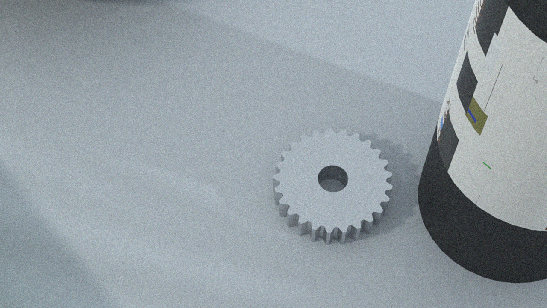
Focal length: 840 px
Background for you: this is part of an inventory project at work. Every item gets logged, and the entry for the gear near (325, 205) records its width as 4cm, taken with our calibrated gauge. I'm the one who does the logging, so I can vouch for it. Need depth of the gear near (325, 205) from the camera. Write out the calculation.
True span = 4.0 cm, as given
Edges: (273, 186), (392, 186)
Span in pixels = 392 − 273 = 119 px
Depth = focal length × true span / span in pixels = 840 × 4.0 / 119 = 28.2 cm
